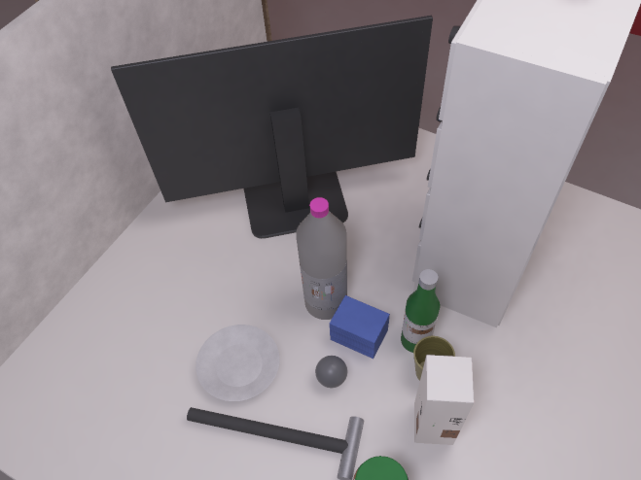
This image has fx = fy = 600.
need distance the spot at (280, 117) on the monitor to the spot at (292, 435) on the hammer I get 587mm.
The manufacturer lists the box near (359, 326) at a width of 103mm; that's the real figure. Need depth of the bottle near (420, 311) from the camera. That's 1045mm.
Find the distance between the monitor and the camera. Depth: 1125mm.
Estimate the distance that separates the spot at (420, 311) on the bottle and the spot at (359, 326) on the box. It comes to 135mm.
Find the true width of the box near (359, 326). 103mm wide.
